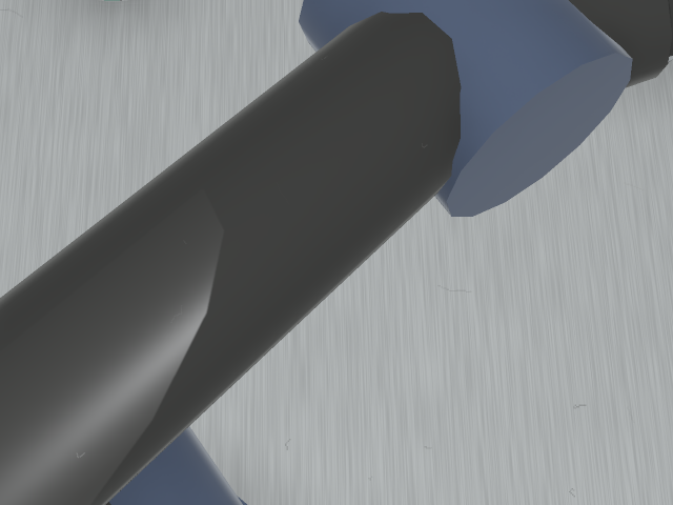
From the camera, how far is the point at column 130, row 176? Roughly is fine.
69 cm
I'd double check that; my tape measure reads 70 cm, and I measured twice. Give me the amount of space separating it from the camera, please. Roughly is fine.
70 cm
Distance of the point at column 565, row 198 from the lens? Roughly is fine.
70 cm
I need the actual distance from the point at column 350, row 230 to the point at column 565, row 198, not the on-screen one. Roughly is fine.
32 cm
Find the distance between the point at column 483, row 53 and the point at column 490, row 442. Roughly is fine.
27 cm
